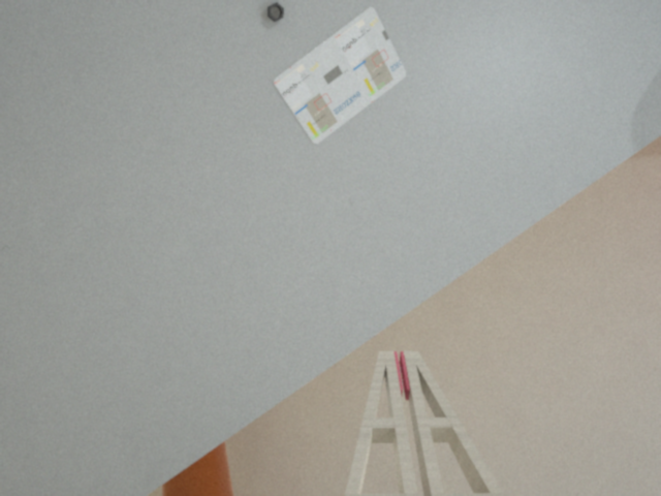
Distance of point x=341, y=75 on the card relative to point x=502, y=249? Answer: 26 inches.
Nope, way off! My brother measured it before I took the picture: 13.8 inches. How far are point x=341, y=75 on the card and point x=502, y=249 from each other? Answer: 13.8 inches.
